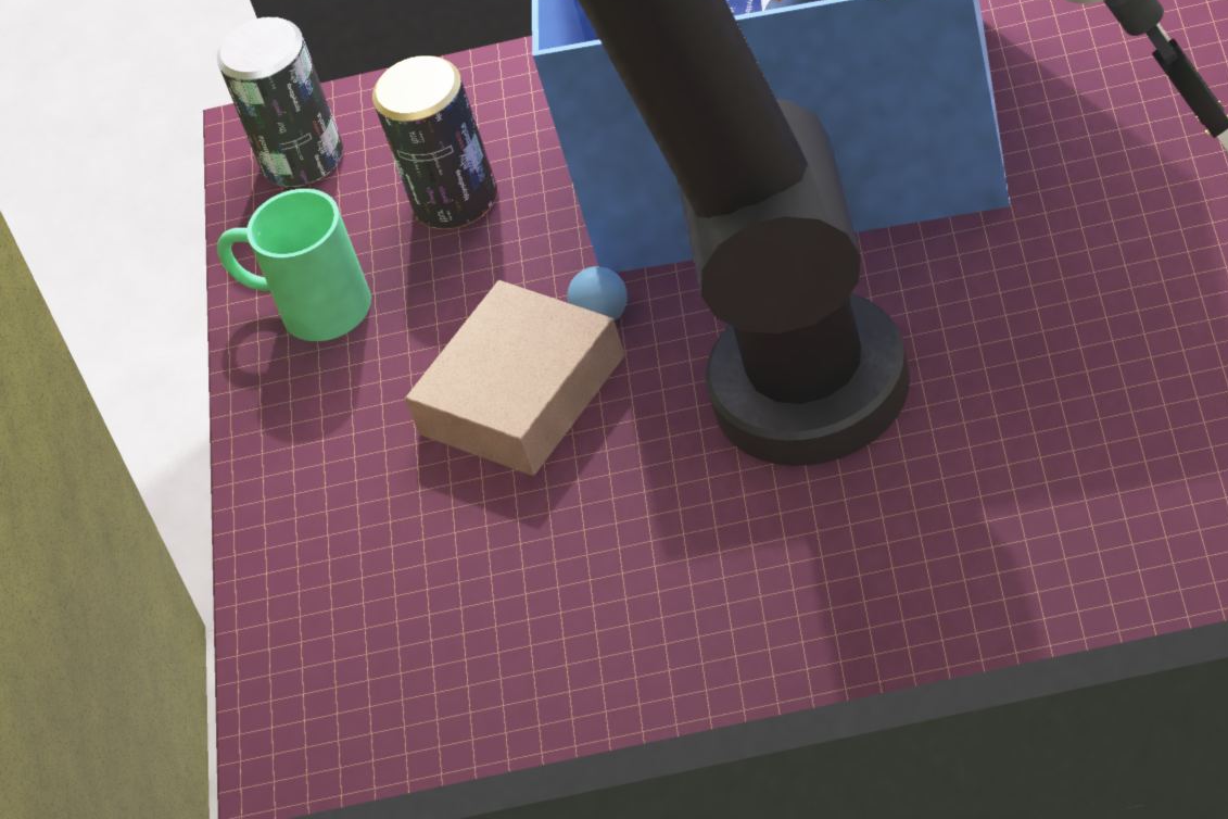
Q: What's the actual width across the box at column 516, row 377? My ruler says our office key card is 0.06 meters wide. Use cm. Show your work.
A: Depth ≈ 239.4 cm
Endpoints: (457, 332), (574, 420)
Apparent size = √((574 - 457)² + (420 - 332)²) = 146 px
Focal length ≈ 3410 px
True size = depth × apparent size / focal length = 239.4 × 146 / 3410 = 10.2 cm
